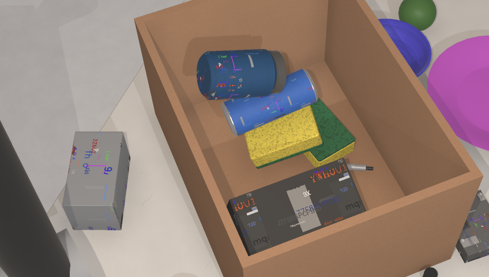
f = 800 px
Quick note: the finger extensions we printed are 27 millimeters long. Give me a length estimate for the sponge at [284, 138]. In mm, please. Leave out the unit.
107

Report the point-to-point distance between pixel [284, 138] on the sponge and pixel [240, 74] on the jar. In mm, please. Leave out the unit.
145

